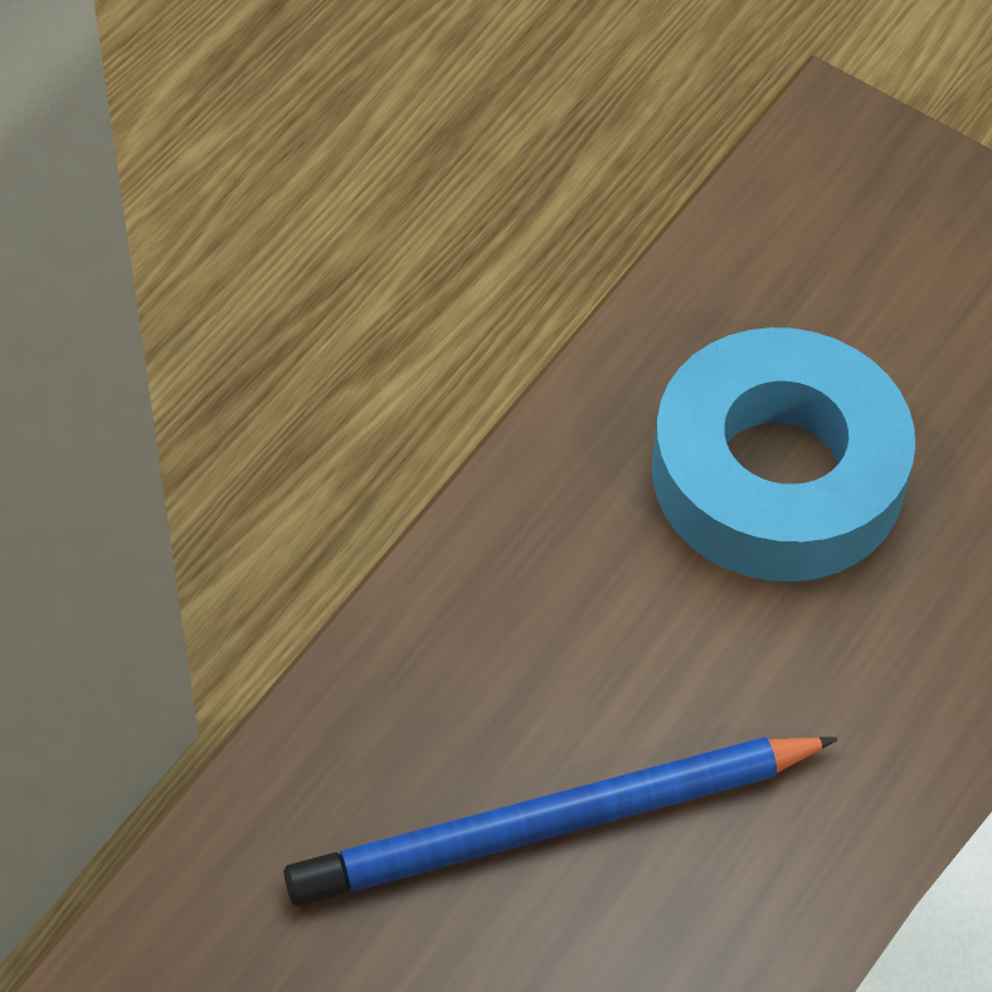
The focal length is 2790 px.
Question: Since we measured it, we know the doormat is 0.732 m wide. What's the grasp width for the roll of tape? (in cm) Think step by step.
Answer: Depth ≈ 70.6 cm
Endpoints: (656, 431), (907, 477)
Size in pixels = √((907 - 656)² + (477 - 431)²) = 255 px
Real size = depth × size in pixels / focal length = 70.6 × 255 / 2790 = 6.5 cm
